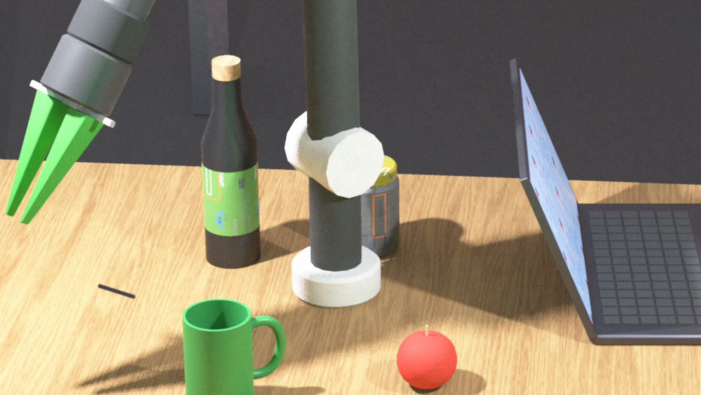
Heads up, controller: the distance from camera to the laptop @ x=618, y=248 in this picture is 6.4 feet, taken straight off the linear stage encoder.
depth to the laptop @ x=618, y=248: 6.4 feet
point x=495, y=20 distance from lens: 13.8 feet
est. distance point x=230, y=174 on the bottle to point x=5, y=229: 0.7 feet
